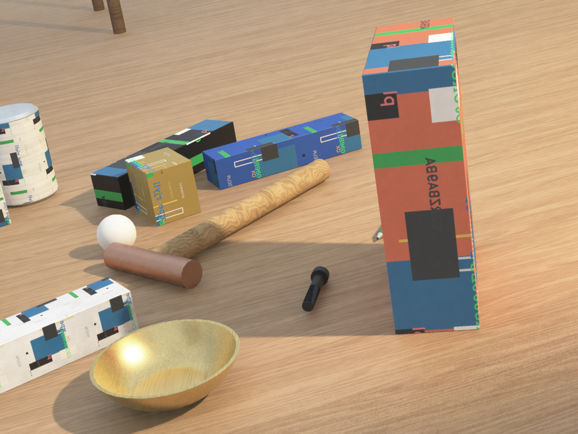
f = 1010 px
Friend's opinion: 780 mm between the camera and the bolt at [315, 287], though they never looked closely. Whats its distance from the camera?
Approx. 857 mm

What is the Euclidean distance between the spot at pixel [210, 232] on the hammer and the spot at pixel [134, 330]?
Approx. 170 mm

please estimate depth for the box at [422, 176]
Approx. 729 mm

